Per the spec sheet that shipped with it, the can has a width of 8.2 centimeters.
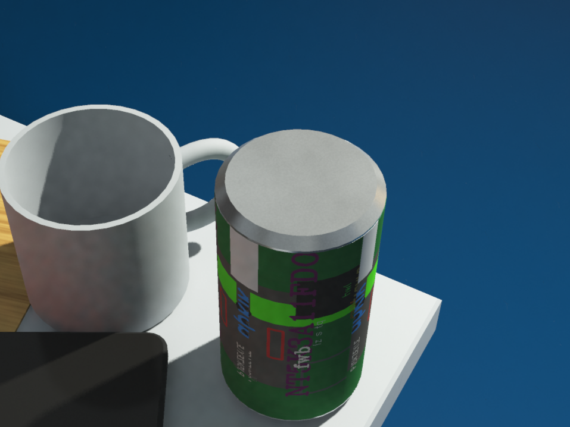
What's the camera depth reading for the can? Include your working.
True span = 8.2 cm (from the question)
Opposite edges: (217, 275), (375, 275)
Span in the image = 375 - 217 = 158 px
Focal length ~ 1010 px
Distance from the camera = focal length * true span / span in the image = 1010 * 8.2 / 158 = 52.4 cm
